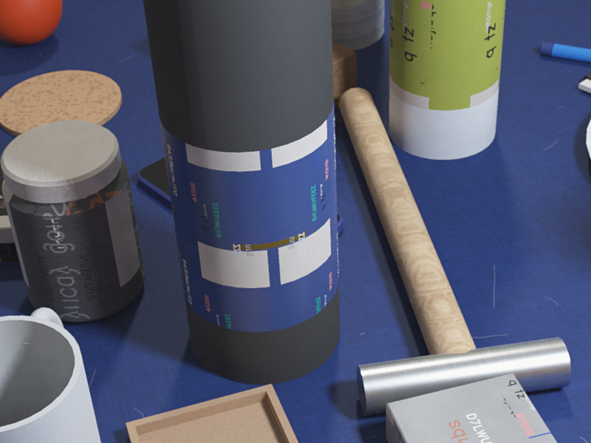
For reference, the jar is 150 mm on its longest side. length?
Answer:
150 mm
